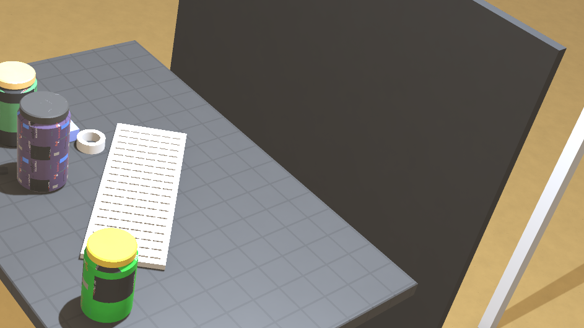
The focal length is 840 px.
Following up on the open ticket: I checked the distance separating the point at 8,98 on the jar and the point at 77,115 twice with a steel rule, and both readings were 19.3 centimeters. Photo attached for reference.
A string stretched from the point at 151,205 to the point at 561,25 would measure 374 centimeters.
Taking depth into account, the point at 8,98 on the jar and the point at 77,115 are 19.3 centimeters apart.
